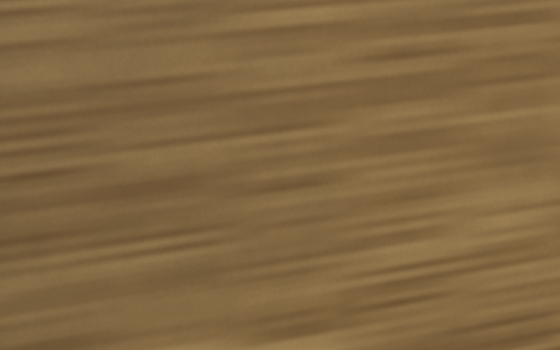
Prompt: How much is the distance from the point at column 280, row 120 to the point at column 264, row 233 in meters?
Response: 0.027 m

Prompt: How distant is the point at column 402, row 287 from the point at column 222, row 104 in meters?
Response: 0.068 m

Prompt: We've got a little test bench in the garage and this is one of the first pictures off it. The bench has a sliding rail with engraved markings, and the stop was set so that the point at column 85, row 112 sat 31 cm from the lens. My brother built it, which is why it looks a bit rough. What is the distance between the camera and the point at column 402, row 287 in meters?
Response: 0.351 m

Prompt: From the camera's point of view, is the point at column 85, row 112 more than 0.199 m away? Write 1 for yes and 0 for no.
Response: 1

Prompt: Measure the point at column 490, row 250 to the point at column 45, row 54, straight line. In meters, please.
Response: 0.124 m

